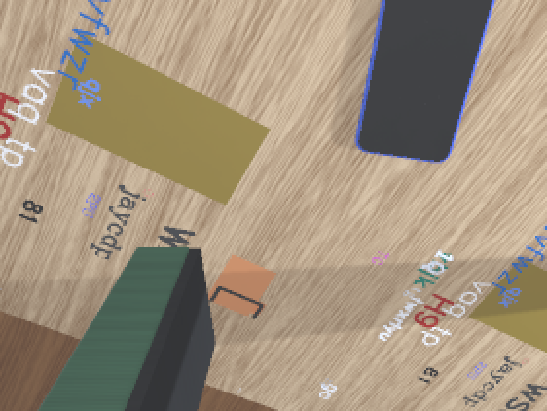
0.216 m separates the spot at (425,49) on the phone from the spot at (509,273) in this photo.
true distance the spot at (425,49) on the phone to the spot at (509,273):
0.216 m.
